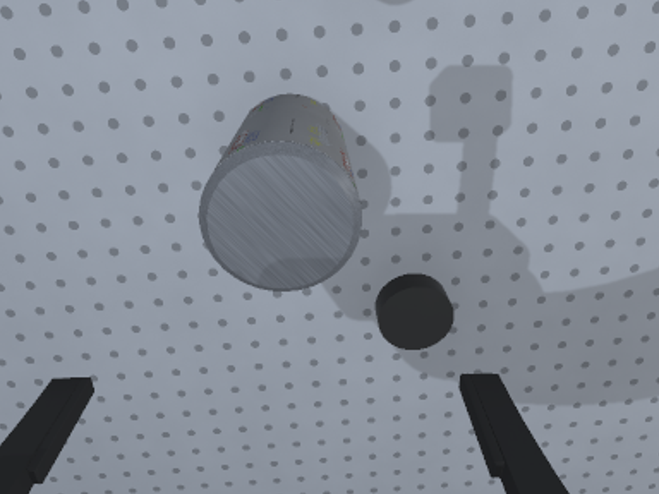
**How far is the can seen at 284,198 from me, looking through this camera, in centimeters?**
18.8 centimetres.

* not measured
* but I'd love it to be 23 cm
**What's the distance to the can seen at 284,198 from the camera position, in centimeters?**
18.8 centimetres.

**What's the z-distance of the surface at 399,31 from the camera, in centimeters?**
27.5 centimetres.

